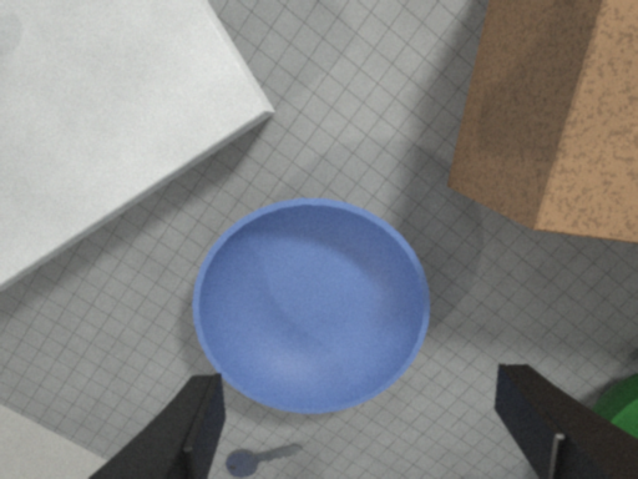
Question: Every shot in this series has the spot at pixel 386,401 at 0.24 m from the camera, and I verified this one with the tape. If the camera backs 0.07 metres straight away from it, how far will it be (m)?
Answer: That comes to 0.31 metres.

